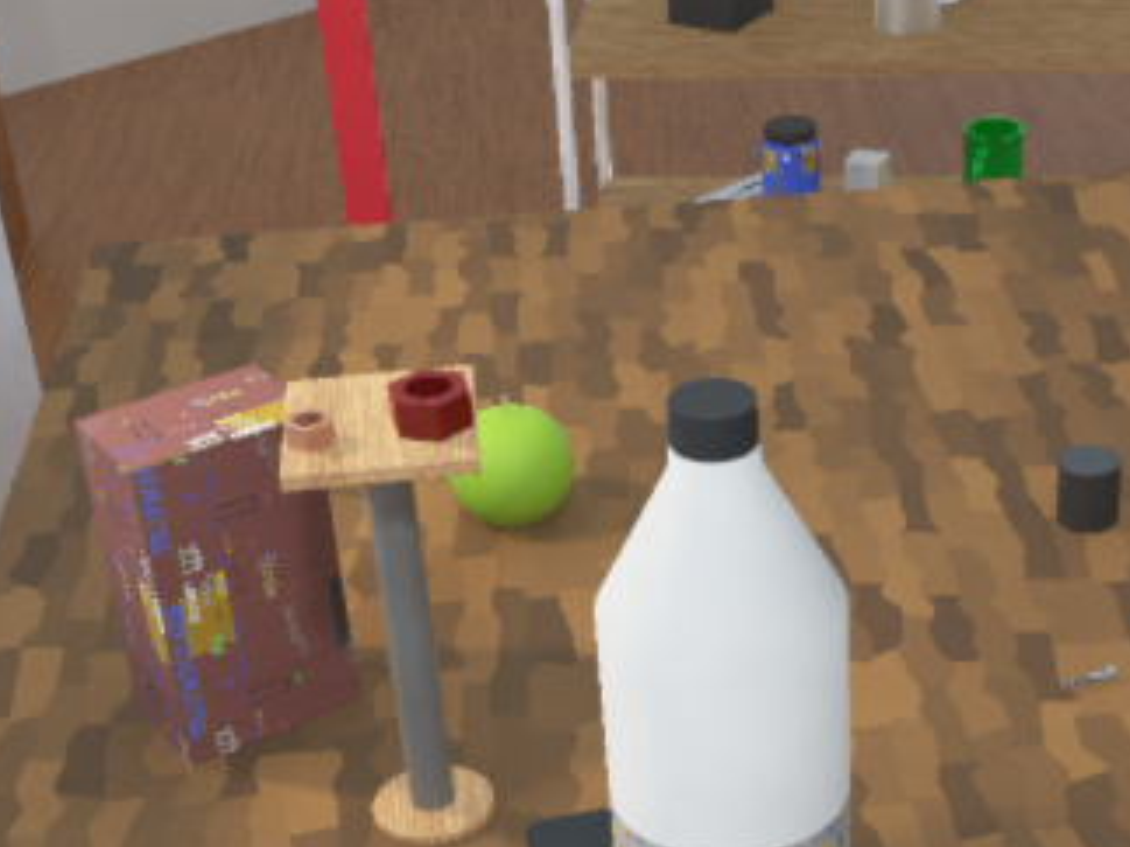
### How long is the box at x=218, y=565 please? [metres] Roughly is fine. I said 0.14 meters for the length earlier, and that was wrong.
0.18

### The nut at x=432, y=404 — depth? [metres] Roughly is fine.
0.95

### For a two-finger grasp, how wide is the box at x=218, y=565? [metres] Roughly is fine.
0.11

